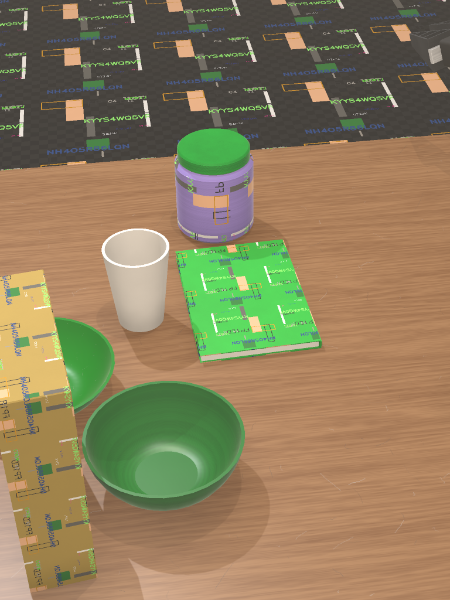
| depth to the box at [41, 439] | 29.6 inches |
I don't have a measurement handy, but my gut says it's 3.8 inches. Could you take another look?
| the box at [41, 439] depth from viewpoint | 29.6 inches |
